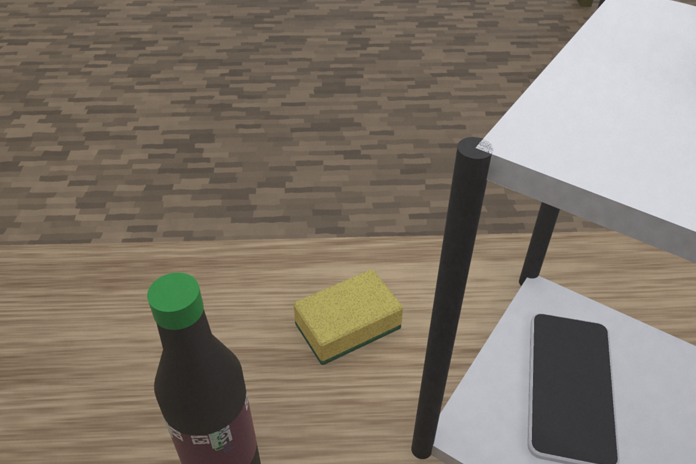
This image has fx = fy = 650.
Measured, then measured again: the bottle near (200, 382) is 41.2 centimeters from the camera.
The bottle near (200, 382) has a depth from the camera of 41.2 centimeters.
